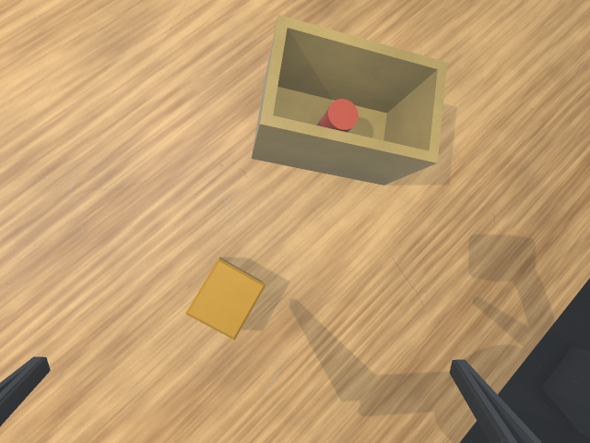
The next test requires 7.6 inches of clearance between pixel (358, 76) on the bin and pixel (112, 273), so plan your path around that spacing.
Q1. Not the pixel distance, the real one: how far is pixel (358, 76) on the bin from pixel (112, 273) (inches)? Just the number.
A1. 7.9

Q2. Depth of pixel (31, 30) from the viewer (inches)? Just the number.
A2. 8.3

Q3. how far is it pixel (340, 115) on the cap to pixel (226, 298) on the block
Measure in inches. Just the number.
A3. 5.2

